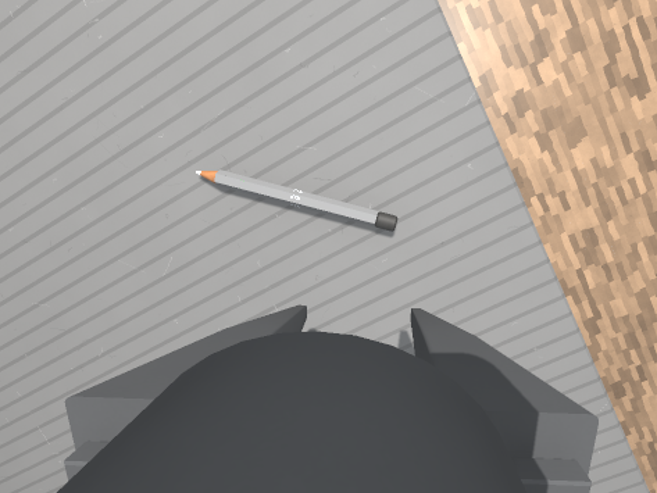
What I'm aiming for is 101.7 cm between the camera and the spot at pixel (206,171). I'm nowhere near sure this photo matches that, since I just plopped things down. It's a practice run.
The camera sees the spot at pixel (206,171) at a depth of 19.5 cm.
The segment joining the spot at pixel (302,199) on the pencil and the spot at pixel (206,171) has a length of 5.2 cm.
